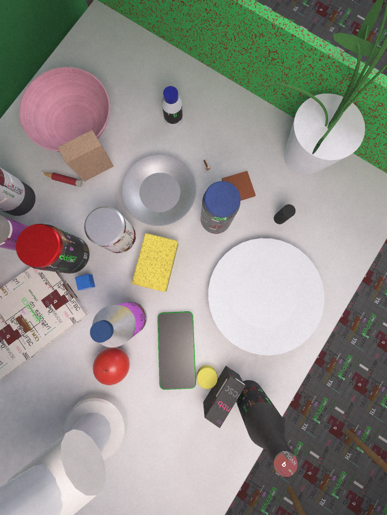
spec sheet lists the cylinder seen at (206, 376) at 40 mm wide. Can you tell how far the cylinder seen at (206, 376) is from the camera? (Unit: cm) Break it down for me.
Real span ~ 4.0 cm (given)
Opposite edges: (197, 377), (217, 377)
Span in the image = 217 - 197 = 20 px
Focal length ~ 280 px
Depth = focal length * real span / span in the image = 280 * 4.0 / 20 = 56.0 cm
